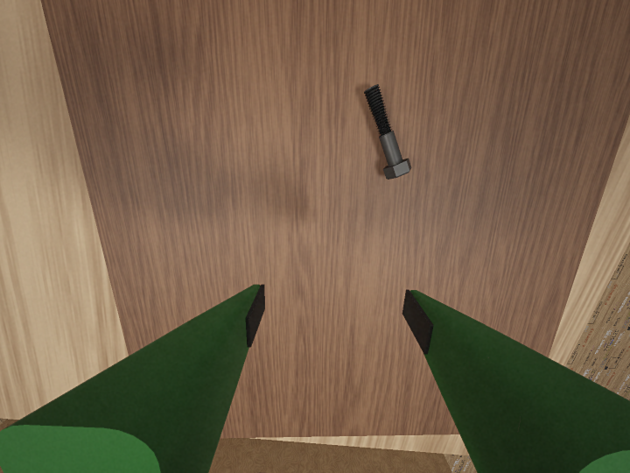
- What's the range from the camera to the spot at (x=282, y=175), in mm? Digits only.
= 208
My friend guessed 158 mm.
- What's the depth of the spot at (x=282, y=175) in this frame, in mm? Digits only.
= 208
